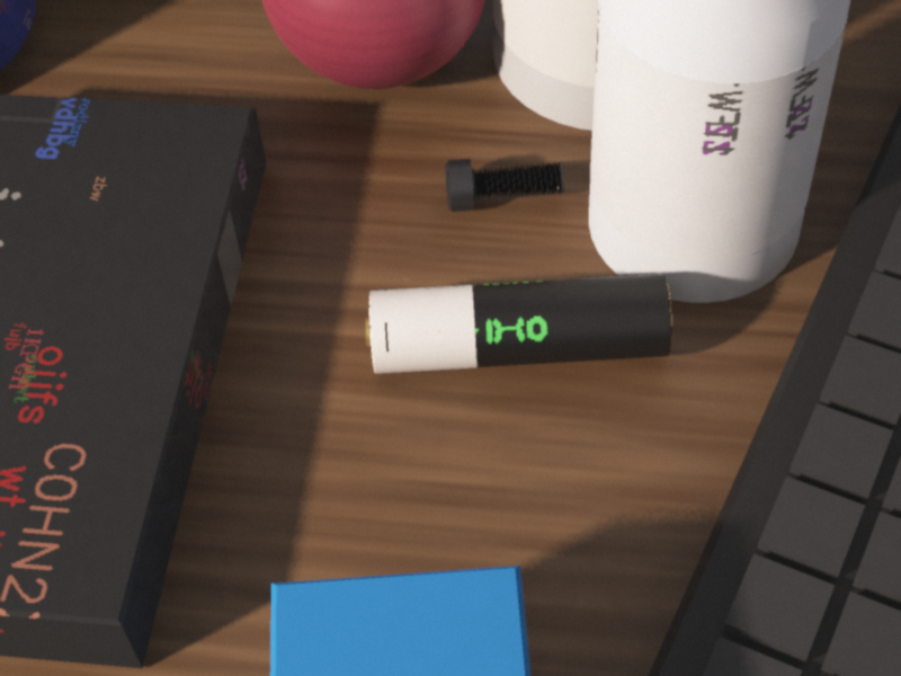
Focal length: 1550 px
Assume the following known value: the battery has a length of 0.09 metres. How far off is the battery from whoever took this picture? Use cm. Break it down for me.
Physical size = 9.0 cm (given)
Edge pixels: (365, 332), (671, 314)
Size in the image = sqrt((671 - 365)^2 + (332 - 314)^2) = 307 px
Distance = focal length * physical size / size in the image = 1550 * 9.0 / 307 = 45.4 cm
